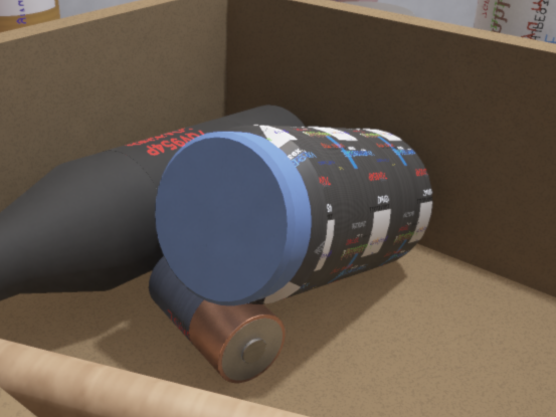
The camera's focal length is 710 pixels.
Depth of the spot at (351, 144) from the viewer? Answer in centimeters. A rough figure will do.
30 cm.

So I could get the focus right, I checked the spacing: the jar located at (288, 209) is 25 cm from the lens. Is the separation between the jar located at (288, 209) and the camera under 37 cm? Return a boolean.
True

